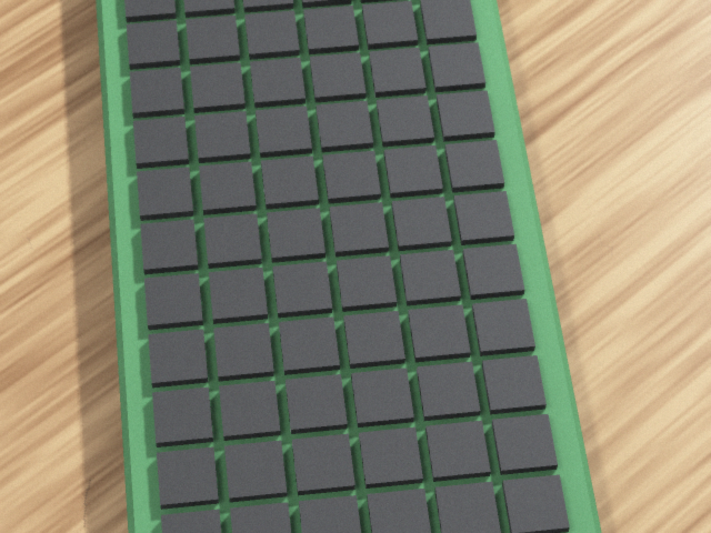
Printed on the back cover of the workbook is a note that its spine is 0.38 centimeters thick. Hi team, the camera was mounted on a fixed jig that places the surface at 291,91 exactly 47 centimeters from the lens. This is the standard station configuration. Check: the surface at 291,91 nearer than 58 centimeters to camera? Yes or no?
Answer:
yes
